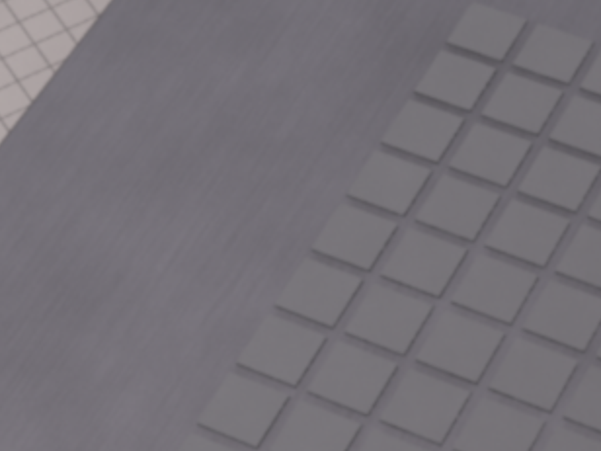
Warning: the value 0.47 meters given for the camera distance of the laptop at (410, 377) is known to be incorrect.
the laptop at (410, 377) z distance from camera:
0.57 meters
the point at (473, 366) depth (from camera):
0.57 meters
